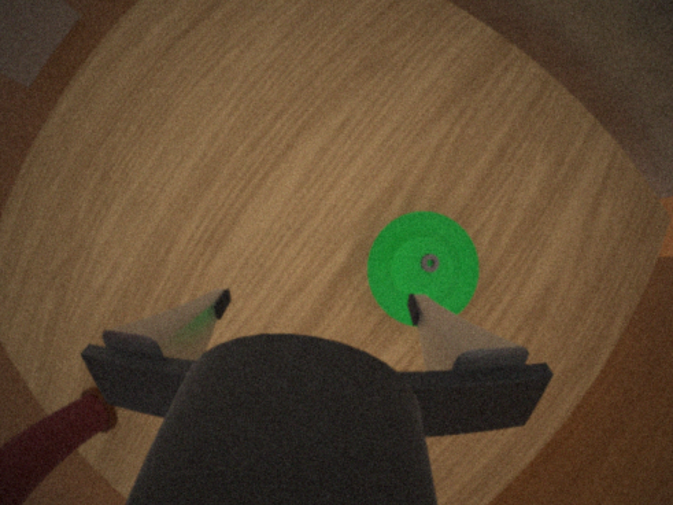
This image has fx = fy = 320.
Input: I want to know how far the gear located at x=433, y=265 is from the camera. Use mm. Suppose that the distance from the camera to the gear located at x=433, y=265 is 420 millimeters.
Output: 420 millimeters
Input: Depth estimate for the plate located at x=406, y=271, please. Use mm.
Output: around 434 millimeters
